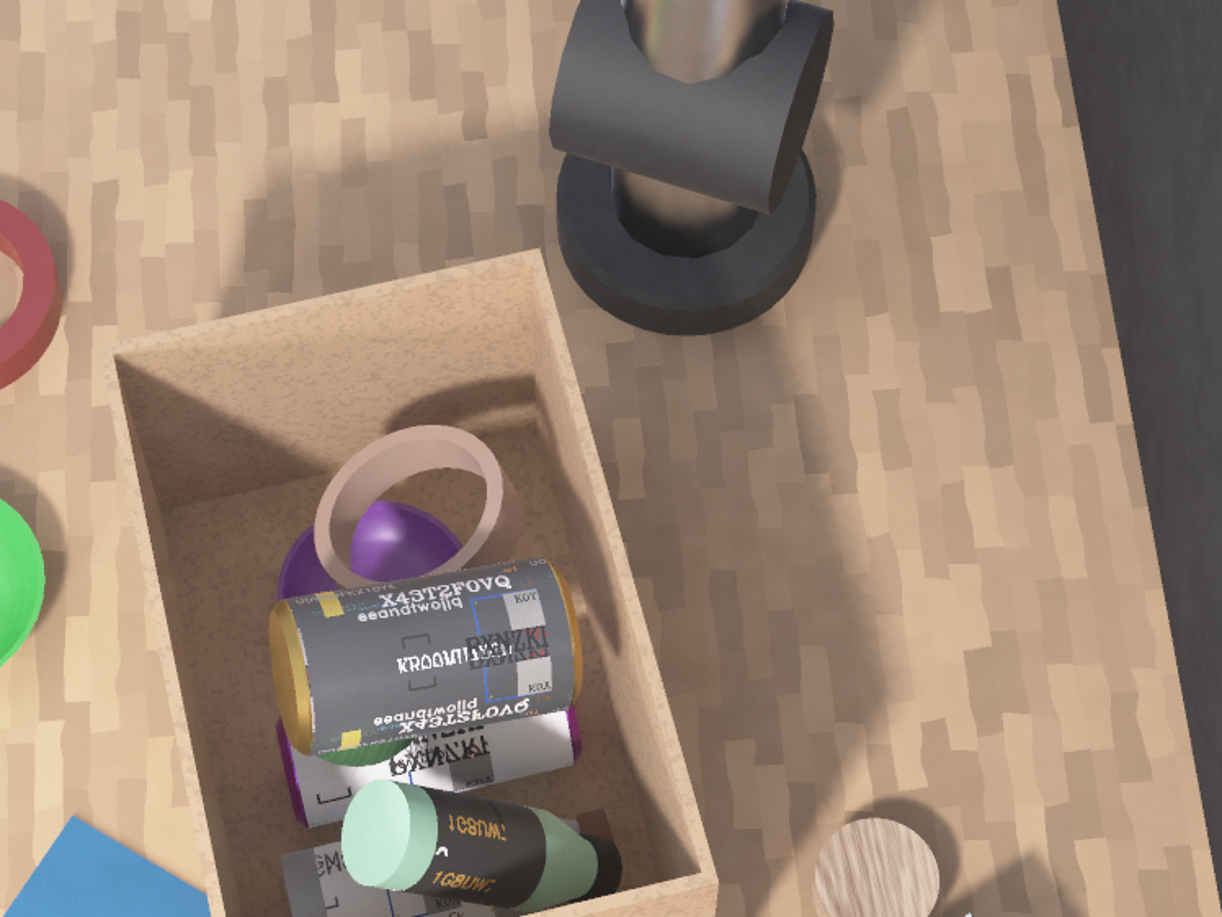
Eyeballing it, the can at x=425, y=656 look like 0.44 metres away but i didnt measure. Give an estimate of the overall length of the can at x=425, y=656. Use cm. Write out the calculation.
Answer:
Distance from the camera ≈ 126.3 cm
Opposite edges: (275, 680), (577, 630)
Apparent size = √((577 − 275)² + (680 − 630)²) = 306 px
Focal length ≈ 3030 px
Physical size = distance from the camera × apparent size ÷ focal length = 126.3 × 306 ÷ 3030 = 12.8 cm
